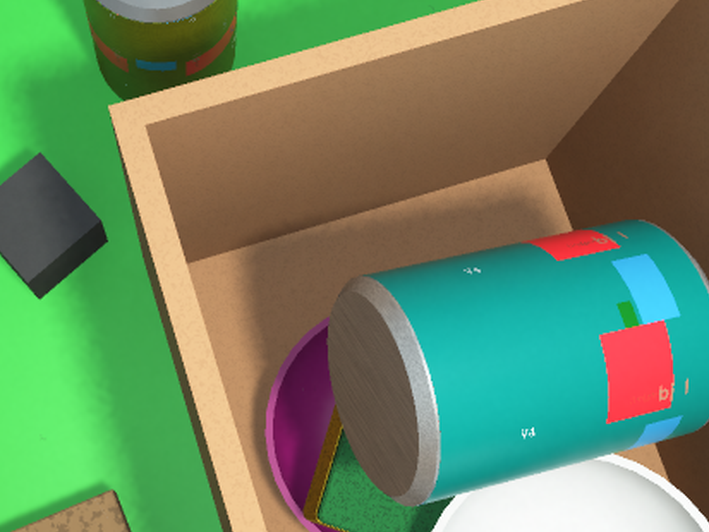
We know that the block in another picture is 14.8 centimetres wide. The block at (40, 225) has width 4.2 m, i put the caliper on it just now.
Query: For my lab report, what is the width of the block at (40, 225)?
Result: It looks closer to 4.2 centimetres, so I'd double-check that 4.2 m.
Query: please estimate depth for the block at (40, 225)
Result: roughly 58.8 centimetres
